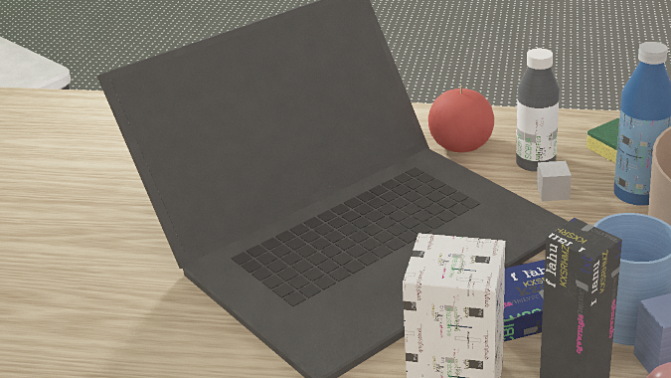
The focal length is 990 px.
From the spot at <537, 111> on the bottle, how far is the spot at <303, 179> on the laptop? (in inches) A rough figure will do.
11
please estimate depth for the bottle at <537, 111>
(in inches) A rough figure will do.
46
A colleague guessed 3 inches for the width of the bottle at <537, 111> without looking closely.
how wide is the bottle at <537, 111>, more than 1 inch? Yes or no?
yes
